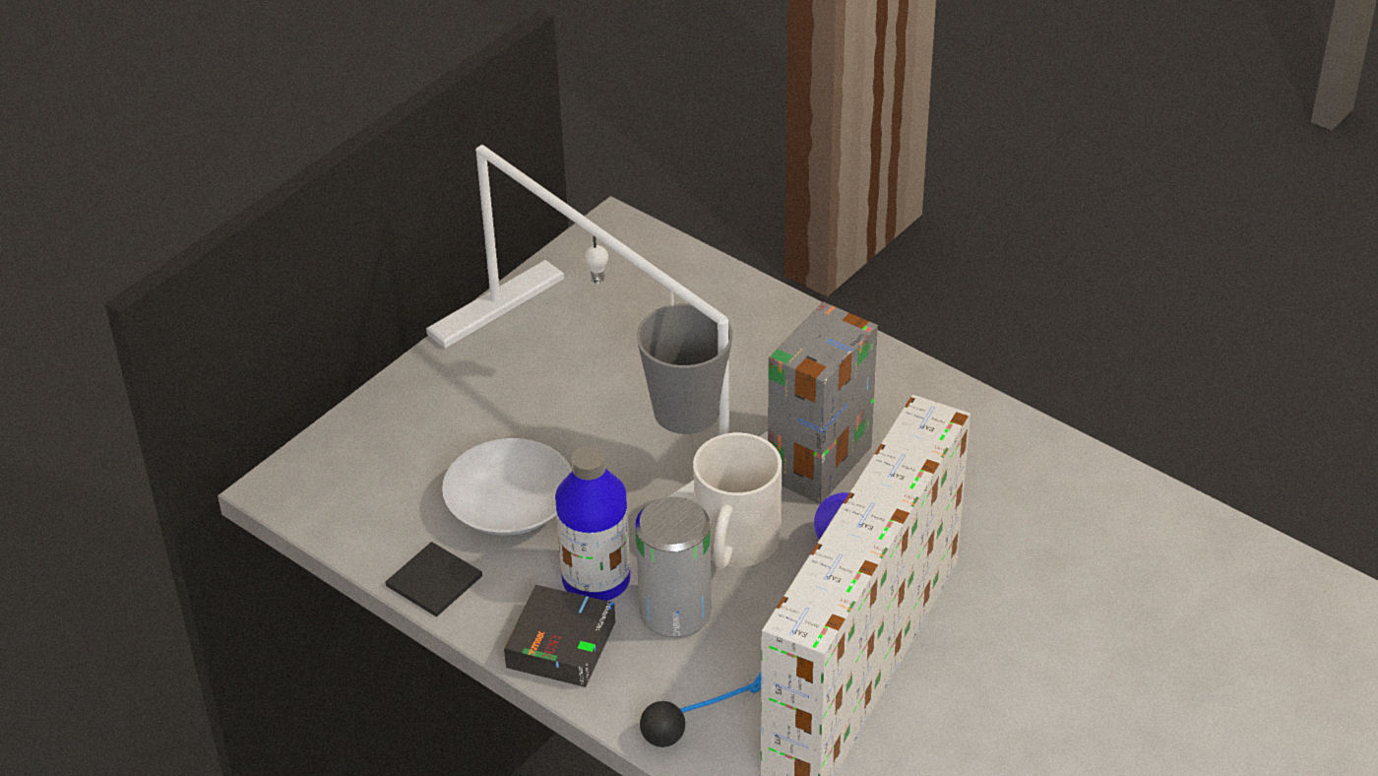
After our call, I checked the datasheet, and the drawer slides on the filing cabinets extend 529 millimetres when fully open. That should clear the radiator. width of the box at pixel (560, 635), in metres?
0.08
